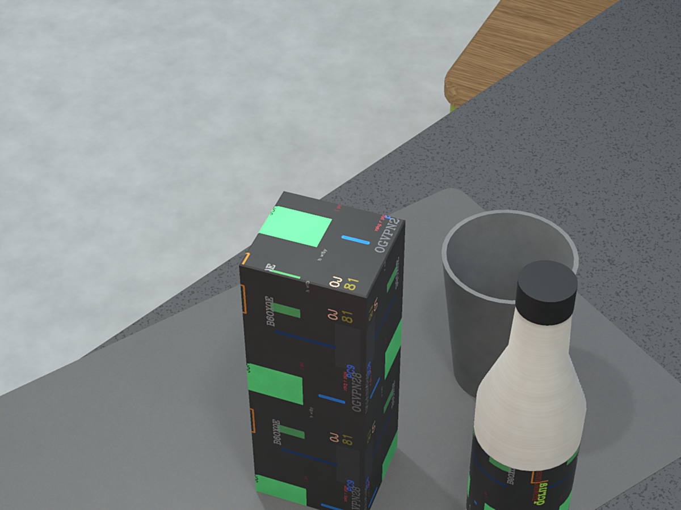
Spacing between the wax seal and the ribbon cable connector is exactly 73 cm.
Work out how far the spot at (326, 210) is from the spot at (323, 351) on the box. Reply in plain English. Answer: It comes to 7.9 cm.
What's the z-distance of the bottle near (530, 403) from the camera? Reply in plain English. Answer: It's roughly 73.9 cm from the lens.
